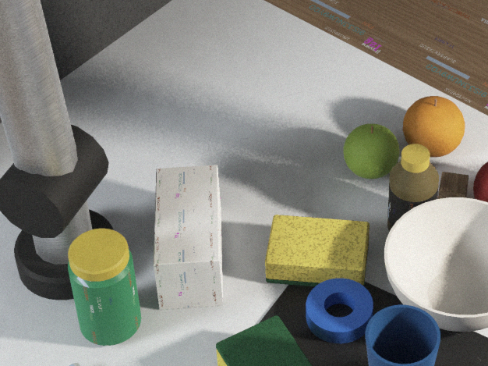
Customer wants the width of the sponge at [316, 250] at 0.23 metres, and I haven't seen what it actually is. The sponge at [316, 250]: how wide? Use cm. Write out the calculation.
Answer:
Distance ≈ 140.8 cm
Endpoints: (314, 285), (319, 218)
Span in the image = sqrt((319 - 314)^2 + (285 - 218)^2) = 67 px
Focal length ≈ 1330 px
True span = distance * span in the image / focal length = 140.8 * 67 / 1330 = 7.1 cm
